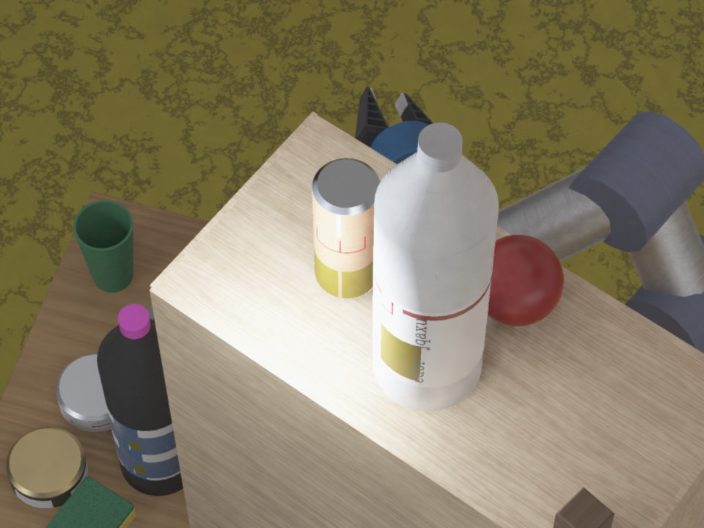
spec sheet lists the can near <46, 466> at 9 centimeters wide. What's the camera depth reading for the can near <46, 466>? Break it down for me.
Actual size ≈ 9.0 cm, as given
Edge pixels: (15, 441), (74, 490)
Size in pixels = √((74 - 15)² + (490 - 441)²) = 77 px
Focal length ≈ 2040 px
Depth = focal length × actual size / size in pixels = 2040 × 9.0 / 77 = 238.4 cm
